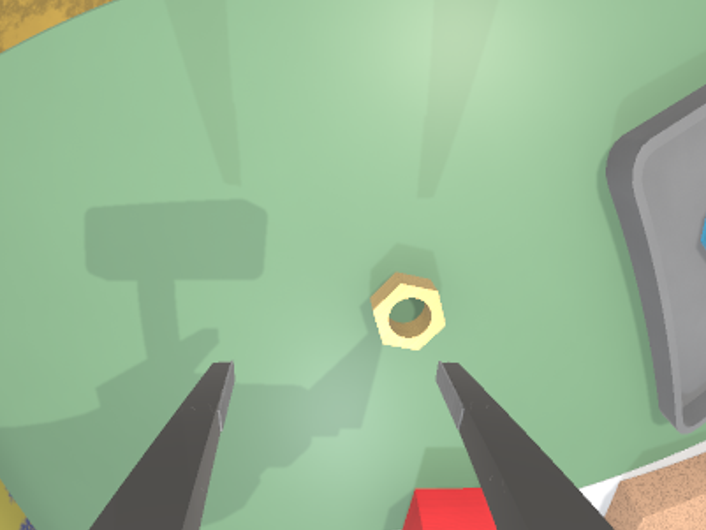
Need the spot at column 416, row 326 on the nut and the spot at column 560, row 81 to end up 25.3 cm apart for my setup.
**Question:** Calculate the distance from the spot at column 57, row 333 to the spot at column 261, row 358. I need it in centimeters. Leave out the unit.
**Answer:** 10.3

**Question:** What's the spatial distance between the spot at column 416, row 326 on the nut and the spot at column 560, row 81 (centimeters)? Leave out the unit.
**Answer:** 11.7

